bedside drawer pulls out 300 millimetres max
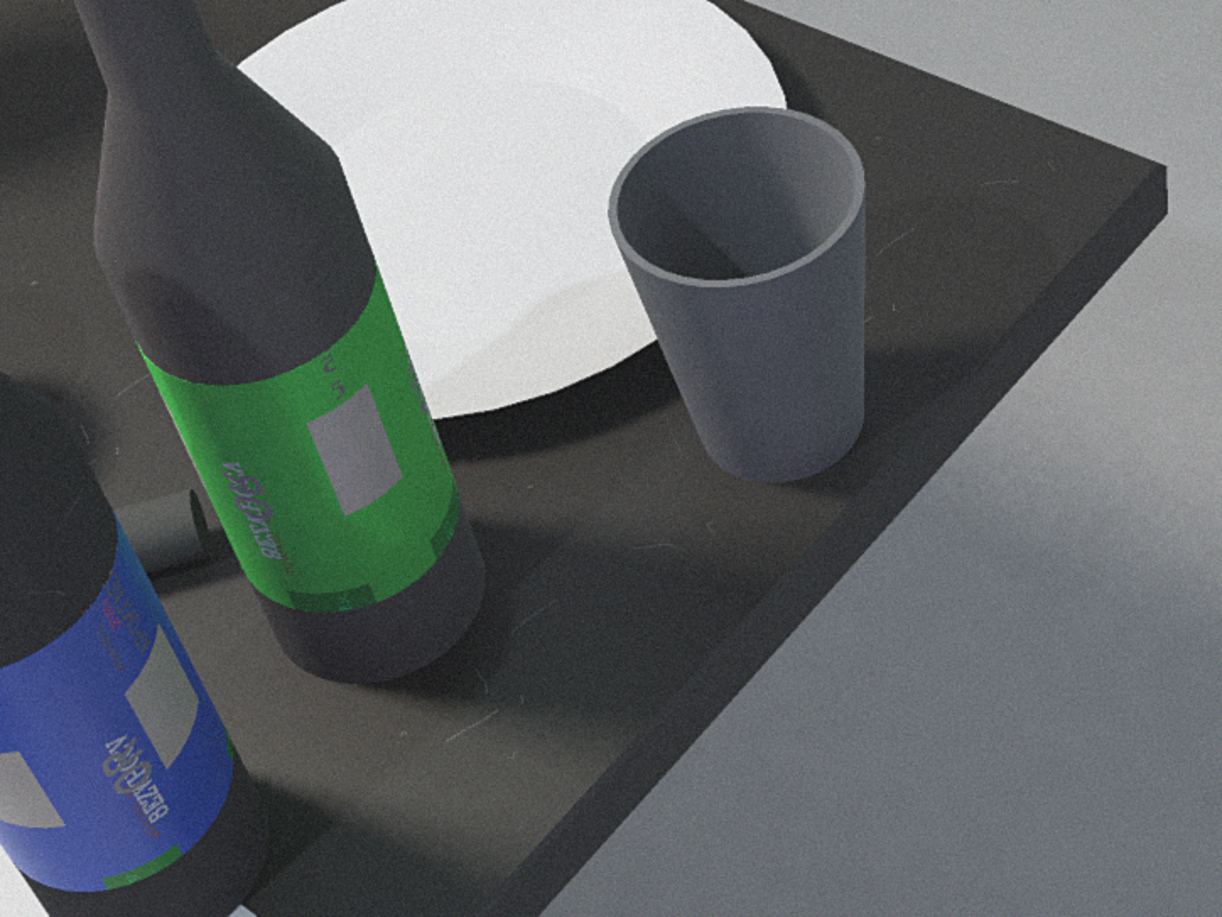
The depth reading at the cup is 815 millimetres.
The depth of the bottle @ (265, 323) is 731 millimetres.
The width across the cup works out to 74 millimetres.
